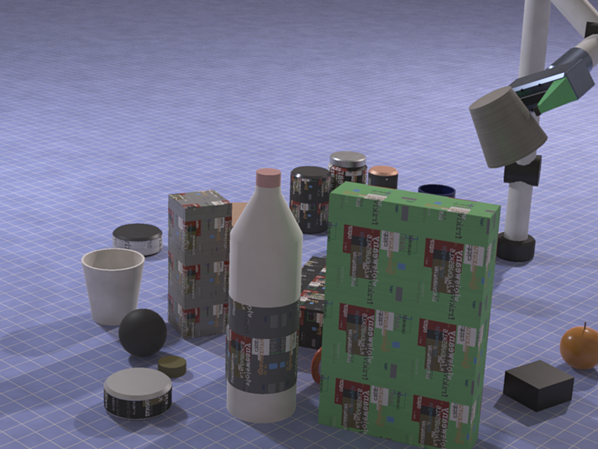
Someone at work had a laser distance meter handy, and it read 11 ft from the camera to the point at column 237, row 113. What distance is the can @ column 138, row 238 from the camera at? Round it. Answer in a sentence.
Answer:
The distance between the lens and the can @ column 138, row 238 is 7 ft.
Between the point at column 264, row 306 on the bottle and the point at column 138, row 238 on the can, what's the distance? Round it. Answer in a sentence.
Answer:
A string stretched from the point at column 264, row 306 on the bottle to the point at column 138, row 238 on the can would measure 2 ft.
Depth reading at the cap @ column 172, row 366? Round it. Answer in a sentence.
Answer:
Along the camera's viewing axis, the cap @ column 172, row 366 is 6 ft out.
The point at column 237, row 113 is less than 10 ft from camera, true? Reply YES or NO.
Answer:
NO.
